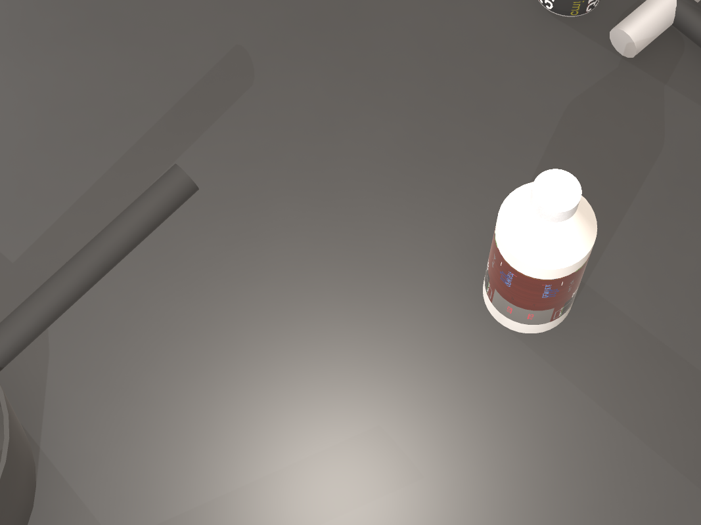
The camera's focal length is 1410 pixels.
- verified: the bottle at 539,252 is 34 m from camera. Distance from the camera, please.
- 34 m can't be right. It looks like about 34 inches.
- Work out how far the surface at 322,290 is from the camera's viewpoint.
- About 39 inches.
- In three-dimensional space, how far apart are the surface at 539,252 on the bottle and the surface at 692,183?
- About 8 inches.
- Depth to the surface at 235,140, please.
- About 41 inches.
